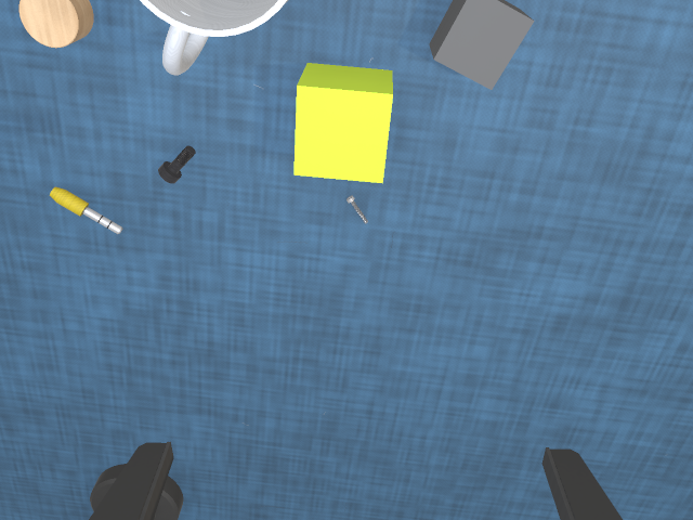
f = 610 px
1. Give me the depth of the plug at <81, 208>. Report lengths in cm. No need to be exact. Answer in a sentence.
Along the camera's viewing axis, the plug at <81, 208> is 45 cm out.
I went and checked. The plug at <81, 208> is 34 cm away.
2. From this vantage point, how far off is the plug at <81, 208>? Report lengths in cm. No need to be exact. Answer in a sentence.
The depth of the plug at <81, 208> is 34 cm.
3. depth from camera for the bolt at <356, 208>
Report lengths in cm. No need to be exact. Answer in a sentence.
The bolt at <356, 208> has a depth from the camera of 34 cm.
